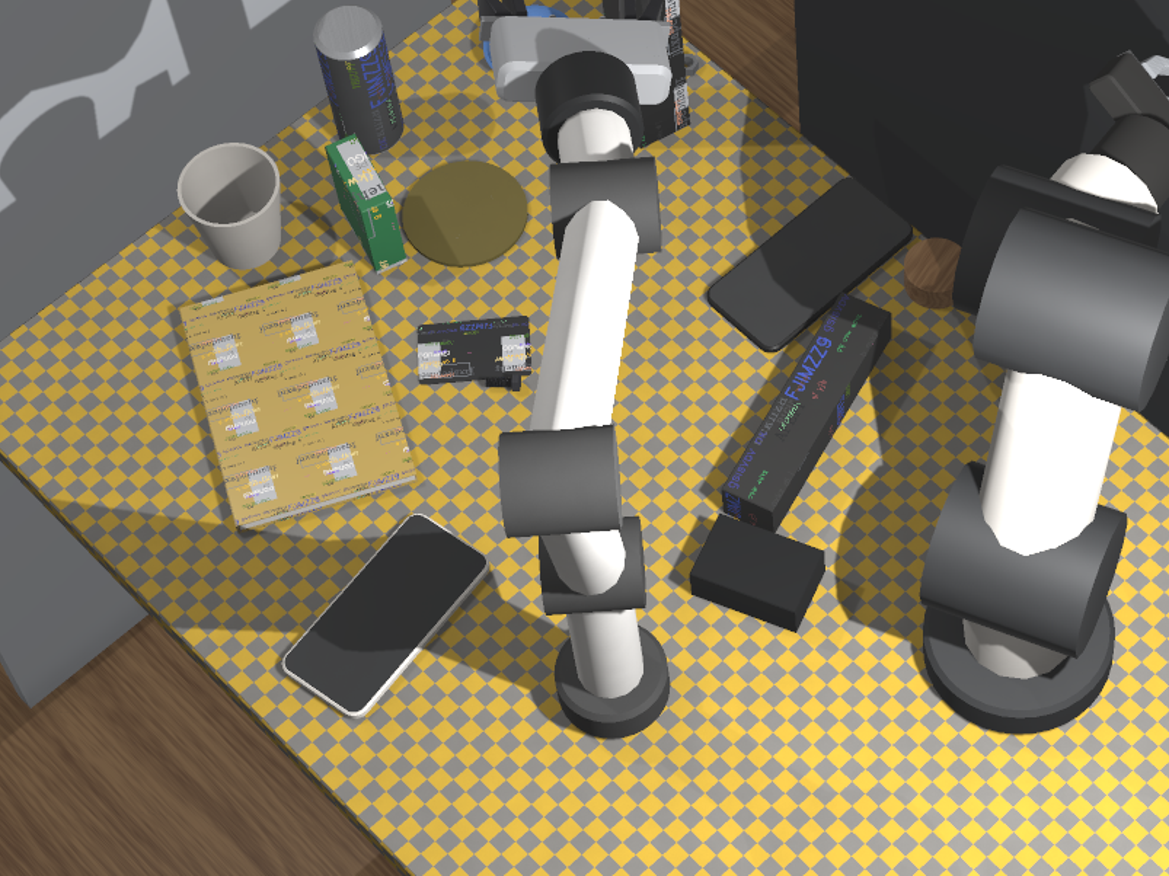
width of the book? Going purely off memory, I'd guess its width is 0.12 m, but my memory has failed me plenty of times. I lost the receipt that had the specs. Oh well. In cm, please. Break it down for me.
Distance ≈ 242.7 cm
Endpoints: (208, 421), (385, 370)
Apparent size = √((385 − 208)² + (421 − 370)²) = 184 px
Focal length ≈ 3210 px
True size = distance × apparent size ÷ focal length = 242.7 × 184 ÷ 3210 = 13.9 cm
